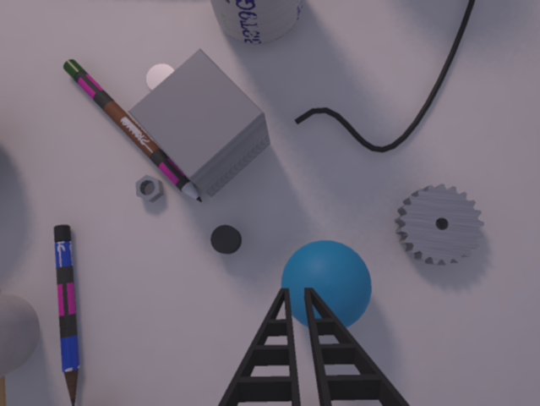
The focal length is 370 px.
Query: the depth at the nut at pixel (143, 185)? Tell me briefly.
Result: I'd estimate 26.1cm.
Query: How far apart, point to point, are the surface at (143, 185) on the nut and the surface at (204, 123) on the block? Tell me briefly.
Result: About 7.9cm, straight-line.
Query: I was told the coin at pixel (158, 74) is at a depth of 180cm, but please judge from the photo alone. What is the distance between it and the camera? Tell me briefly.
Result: About 27.7cm from the camera.
